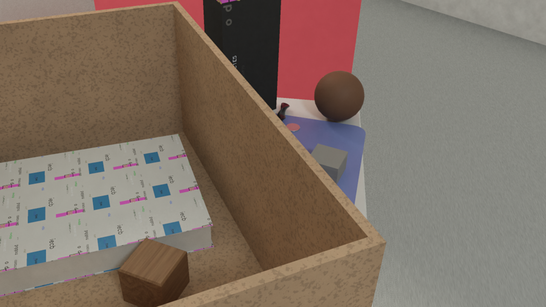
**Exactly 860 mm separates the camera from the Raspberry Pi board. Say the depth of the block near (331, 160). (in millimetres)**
587 mm

